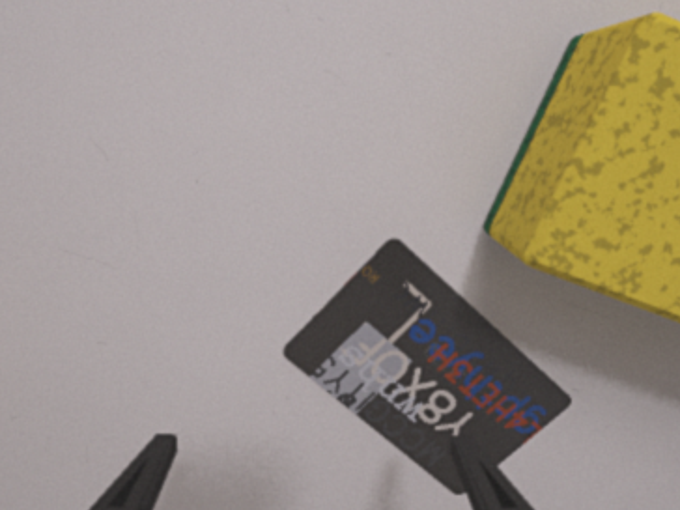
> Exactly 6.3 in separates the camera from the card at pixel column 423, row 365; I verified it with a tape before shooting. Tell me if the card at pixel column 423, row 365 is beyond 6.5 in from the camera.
no
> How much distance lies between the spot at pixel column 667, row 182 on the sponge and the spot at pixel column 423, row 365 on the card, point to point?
Straight line: 3.2 in.
